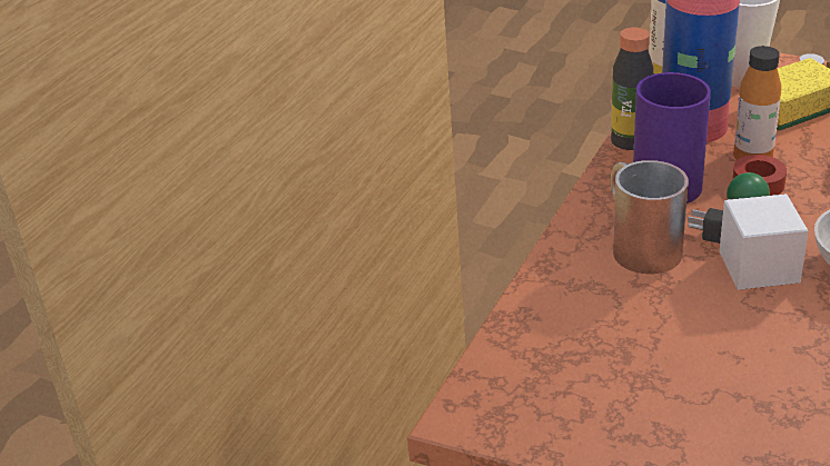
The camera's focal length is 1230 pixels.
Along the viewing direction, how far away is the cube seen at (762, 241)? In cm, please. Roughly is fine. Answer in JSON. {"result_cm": 111}
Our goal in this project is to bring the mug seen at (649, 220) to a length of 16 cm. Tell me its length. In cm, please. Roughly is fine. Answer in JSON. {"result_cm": 11}
